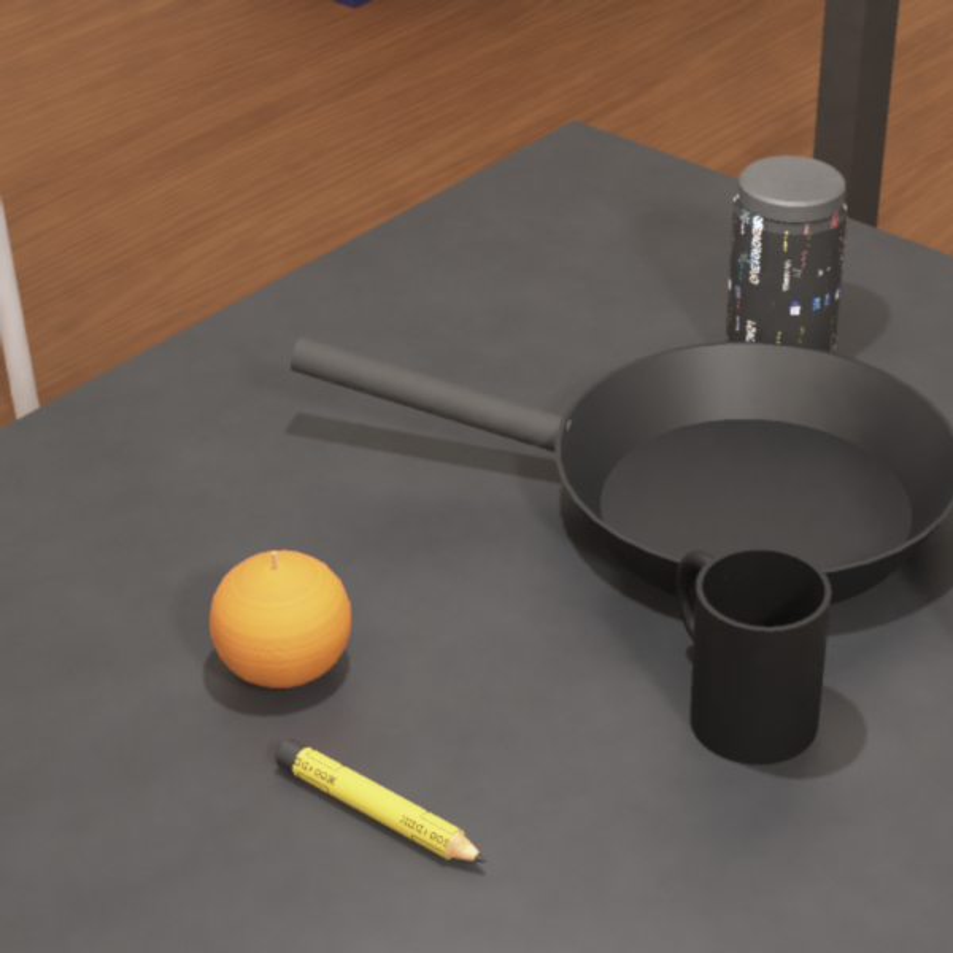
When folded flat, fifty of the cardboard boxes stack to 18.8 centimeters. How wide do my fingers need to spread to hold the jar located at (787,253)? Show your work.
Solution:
Depth ≈ 127.9 cm
Edges: (731, 246), (841, 256)
Apparent span = √((841 - 731)² + (256 - 246)²) = 110 px
Focal length ≈ 2030 px
Actual span = depth · apparent span / focal length = 127.9 · 110 / 2030 = 6.9 cm
